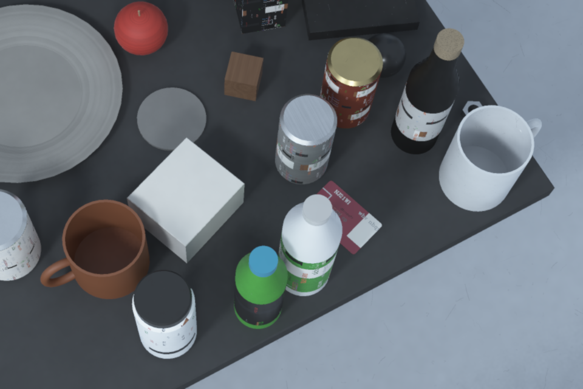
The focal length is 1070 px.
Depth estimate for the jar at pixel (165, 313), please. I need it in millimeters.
Its depth is about 1113 millimeters.
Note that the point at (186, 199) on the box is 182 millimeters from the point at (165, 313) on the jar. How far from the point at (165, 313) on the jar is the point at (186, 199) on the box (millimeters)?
I get 182 millimeters.
